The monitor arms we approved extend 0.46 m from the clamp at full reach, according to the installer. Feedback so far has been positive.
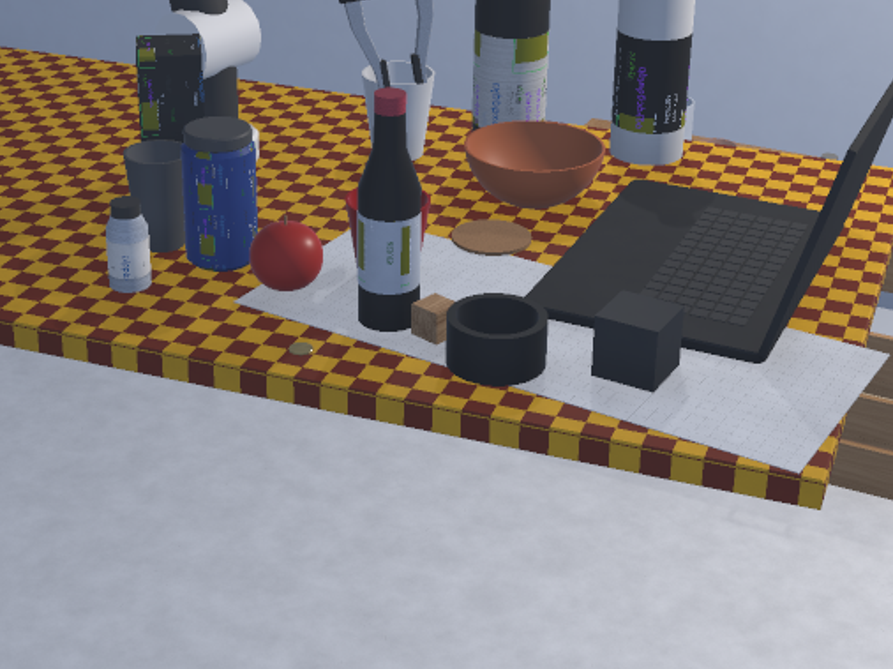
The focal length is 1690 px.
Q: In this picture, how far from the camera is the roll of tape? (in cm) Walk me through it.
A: Actual size ~ 8.9 cm
Edge pixels: (447, 339), (546, 339)
Apparent size = 546 - 447 = 99 px
Depth = focal length * actual size / apparent size = 1690 * 8.9 / 99 = 151.9 cm
